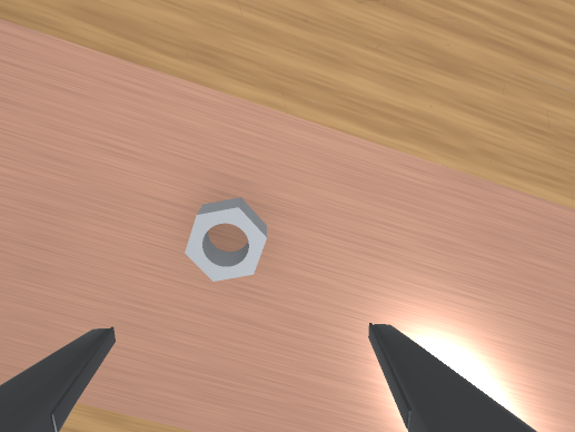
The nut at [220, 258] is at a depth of 20.7 centimetres.
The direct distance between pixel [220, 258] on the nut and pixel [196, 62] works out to 10.5 centimetres.
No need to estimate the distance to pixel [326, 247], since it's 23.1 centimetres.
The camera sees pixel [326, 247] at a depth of 23.1 centimetres.
